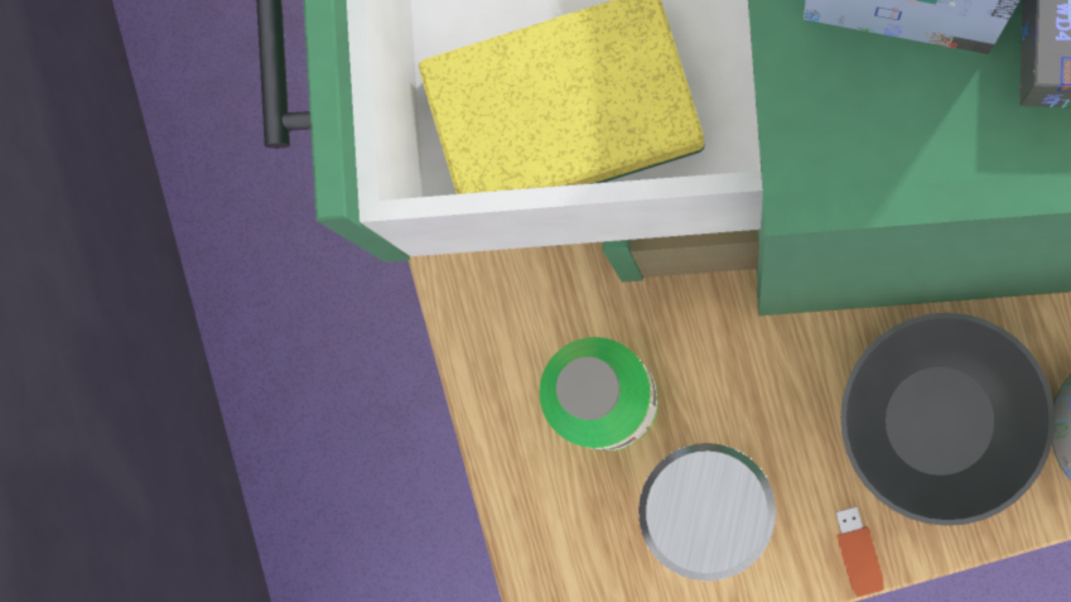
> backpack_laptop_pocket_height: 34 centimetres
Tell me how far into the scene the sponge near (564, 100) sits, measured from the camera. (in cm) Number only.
73.4
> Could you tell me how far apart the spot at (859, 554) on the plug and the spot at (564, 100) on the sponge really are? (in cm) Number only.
30.8
